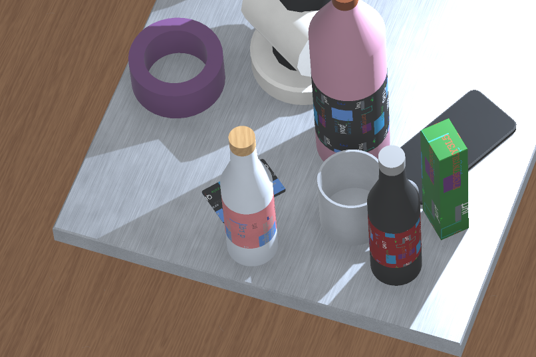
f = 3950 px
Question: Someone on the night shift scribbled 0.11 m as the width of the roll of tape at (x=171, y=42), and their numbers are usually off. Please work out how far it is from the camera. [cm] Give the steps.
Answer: Actual size ≈ 11.2 cm
Edge pixels: (130, 73), (223, 62)
Apparent size = √((223 − 130)² + (73 − 62)²) = 94 px
Depth = focal length × actual size / apparent size = 3950 × 11.2 / 94 = 470.6 cm
